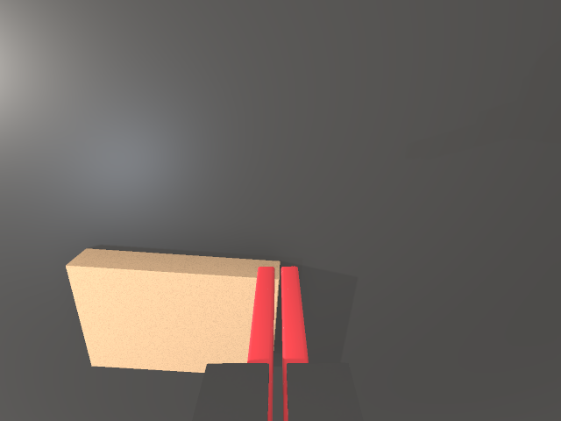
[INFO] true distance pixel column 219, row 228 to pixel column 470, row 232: 22.9cm
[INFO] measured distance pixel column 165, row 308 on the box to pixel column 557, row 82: 36.4cm
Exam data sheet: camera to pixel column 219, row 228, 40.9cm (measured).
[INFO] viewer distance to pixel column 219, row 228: 40.9cm
